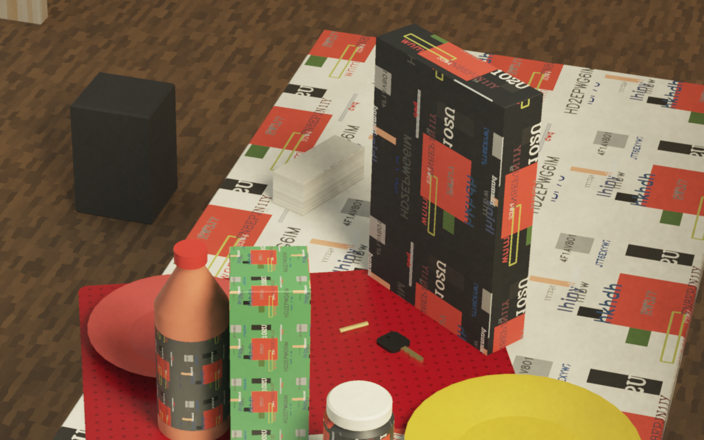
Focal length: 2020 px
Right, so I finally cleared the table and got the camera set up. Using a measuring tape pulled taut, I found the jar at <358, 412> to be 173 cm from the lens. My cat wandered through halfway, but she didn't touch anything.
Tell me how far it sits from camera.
173 cm

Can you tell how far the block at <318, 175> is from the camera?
220 cm

